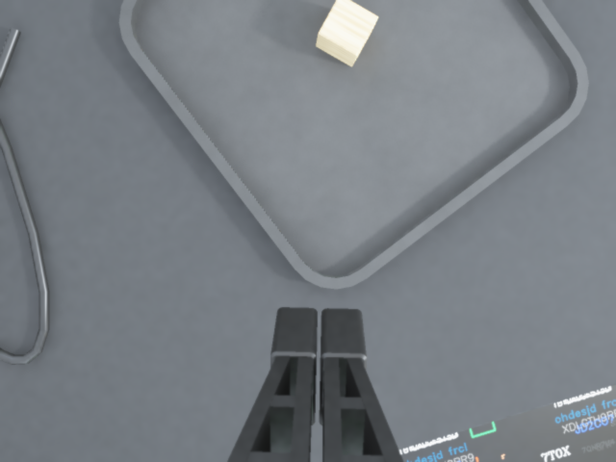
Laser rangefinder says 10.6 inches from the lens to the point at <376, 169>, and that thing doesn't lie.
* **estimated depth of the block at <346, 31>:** 9.7 inches
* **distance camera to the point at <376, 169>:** 10.6 inches
